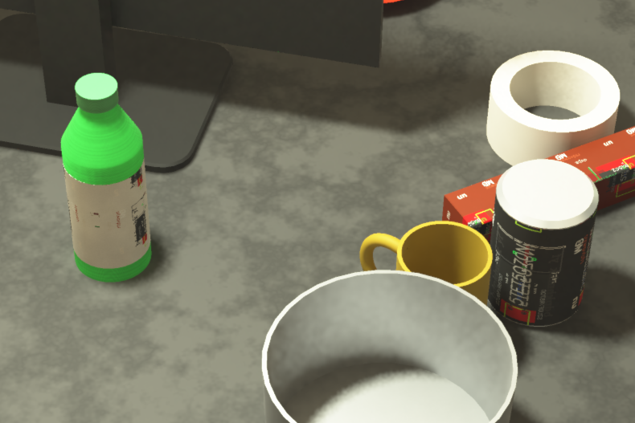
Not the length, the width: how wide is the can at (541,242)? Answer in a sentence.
I'd estimate 0.07 metres.
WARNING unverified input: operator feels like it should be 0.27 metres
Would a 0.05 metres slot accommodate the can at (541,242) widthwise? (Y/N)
N
